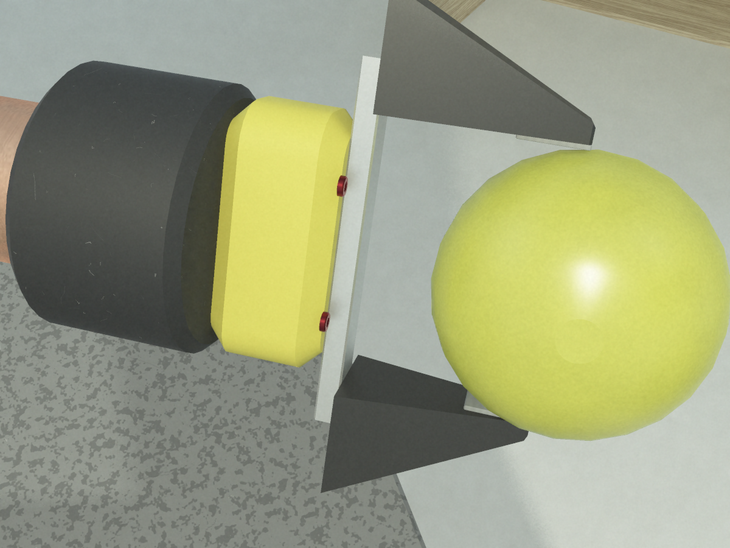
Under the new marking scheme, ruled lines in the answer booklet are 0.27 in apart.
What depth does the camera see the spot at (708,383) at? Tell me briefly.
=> Roughly 54.2 in.
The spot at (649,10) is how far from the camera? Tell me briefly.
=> About 73.4 in.
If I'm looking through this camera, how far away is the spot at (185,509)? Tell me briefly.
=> That's 12.7 in.
